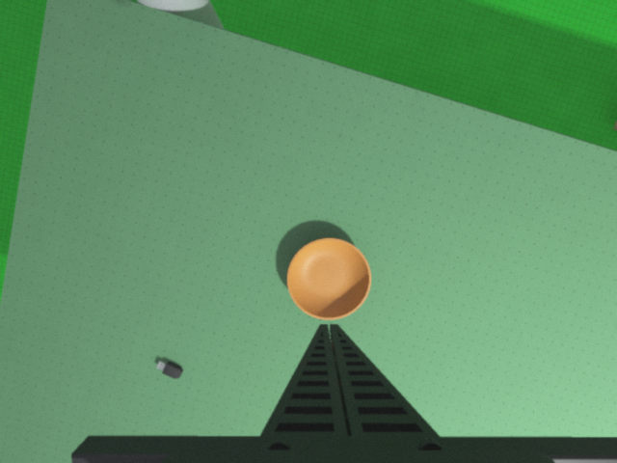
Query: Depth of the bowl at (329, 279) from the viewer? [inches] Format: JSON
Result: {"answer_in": 16.4}
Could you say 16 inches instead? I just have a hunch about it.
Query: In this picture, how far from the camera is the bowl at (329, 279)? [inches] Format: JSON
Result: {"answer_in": 16.4}
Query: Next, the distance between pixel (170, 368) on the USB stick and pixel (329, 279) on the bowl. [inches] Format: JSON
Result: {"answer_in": 11.1}
